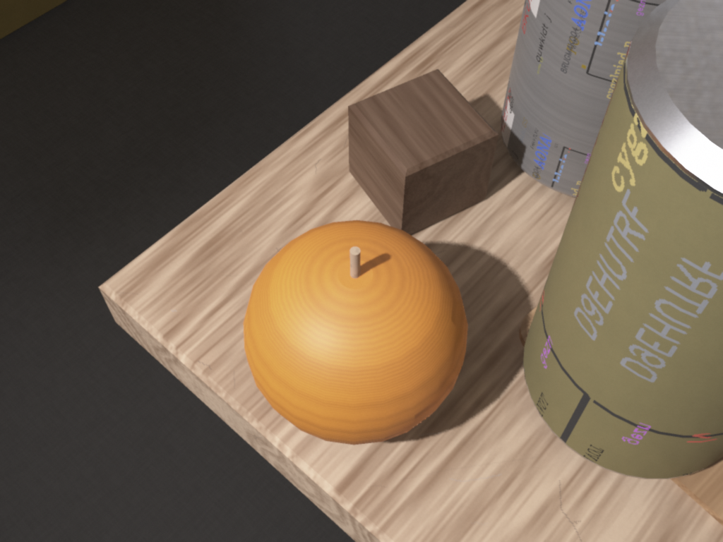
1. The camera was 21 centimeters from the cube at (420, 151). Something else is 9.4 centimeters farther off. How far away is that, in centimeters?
30.4
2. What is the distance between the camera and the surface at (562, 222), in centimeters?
23.4
